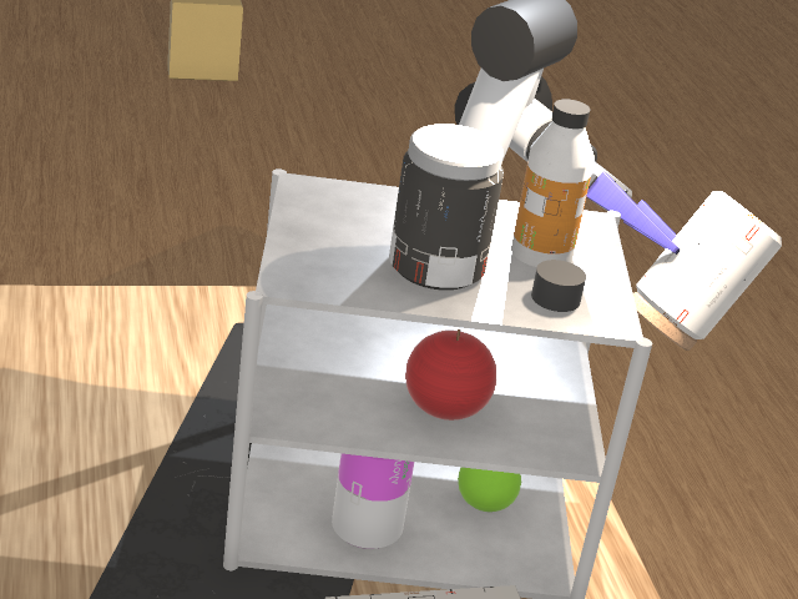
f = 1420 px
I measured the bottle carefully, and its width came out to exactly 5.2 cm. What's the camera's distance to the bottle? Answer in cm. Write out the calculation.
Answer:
Real size = 5.2 cm, as given
Endpoints: (525, 177), (586, 190)
Size in pixels = √((586 - 525)² + (190 - 177)²) = 62 px
Distance = focal length · real size / size in pixels = 1420 · 5.2 / 62 = 119.1 cm
